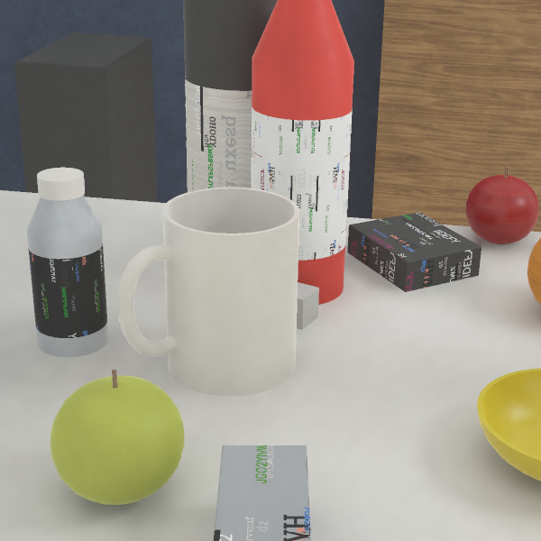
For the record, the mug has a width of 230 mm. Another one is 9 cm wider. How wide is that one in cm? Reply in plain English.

That comes to 32 cm.

